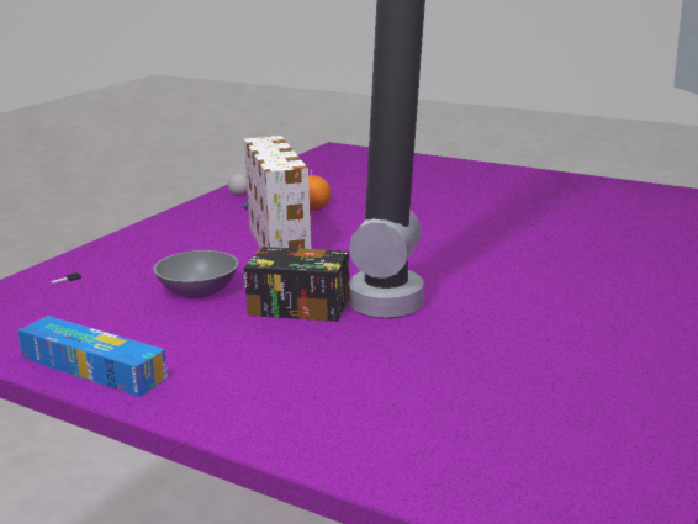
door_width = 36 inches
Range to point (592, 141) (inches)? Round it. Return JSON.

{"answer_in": 201}

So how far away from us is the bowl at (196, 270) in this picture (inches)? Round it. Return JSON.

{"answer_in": 52}

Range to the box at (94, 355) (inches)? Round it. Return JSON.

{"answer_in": 41}

